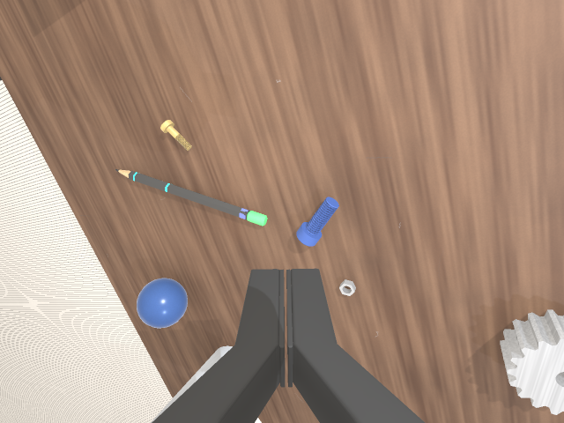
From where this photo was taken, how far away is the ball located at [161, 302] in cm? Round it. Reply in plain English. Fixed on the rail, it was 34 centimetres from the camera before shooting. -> The depth of the ball located at [161, 302] is 34 centimetres.
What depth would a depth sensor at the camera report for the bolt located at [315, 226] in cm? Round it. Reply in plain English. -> In camera coordinates, the bolt located at [315, 226] has a depth of 27 centimetres.
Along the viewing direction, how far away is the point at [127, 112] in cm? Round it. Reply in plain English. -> The range from the camera to the point at [127, 112] is 31 centimetres.
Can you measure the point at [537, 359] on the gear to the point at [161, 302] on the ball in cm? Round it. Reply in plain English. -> From the point at [537, 359] on the gear to the point at [161, 302] on the ball it is 32 centimetres.
